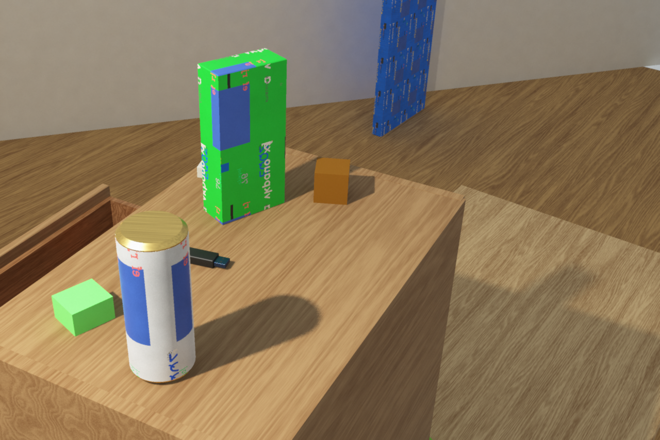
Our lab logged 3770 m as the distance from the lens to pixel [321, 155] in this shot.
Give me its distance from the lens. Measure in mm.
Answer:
About 3770 mm, going by the photo. Is 3770 m a typo?
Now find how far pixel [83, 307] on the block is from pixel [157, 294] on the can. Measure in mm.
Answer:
About 123 mm
